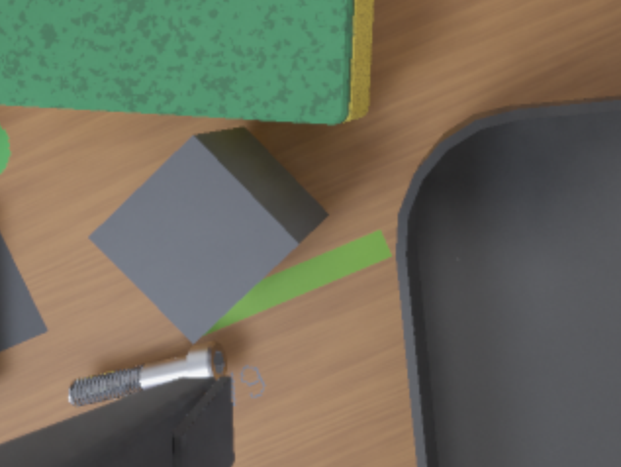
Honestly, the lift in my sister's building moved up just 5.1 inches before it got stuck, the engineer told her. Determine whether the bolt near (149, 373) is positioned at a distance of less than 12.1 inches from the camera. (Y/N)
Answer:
Y
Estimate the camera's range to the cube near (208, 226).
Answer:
About 6.4 inches.
